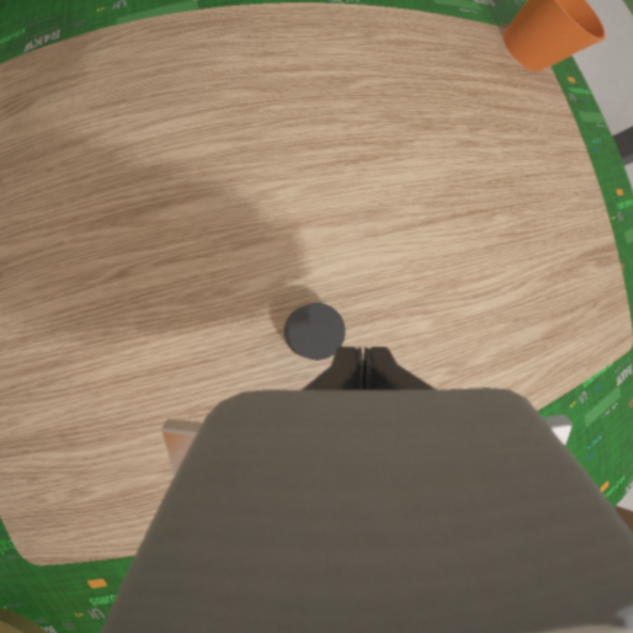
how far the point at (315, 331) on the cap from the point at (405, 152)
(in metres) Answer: 0.151 meters
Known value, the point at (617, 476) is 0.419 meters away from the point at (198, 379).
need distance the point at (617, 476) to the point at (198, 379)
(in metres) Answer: 0.419 meters
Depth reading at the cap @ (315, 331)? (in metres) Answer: 0.202 meters
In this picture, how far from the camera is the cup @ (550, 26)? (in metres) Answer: 0.217 meters
